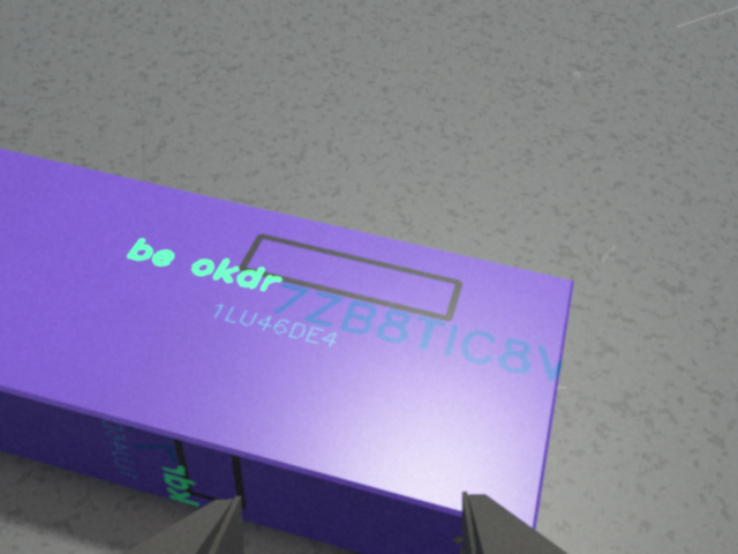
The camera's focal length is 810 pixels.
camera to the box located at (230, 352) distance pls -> Approximately 18 centimeters.
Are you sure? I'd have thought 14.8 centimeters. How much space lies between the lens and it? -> It's 18 centimeters away.
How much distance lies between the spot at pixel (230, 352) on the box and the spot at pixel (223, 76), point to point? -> About 16 centimeters.
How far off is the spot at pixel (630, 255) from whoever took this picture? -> About 24.9 centimeters.
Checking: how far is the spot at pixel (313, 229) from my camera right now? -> About 20.9 centimeters.
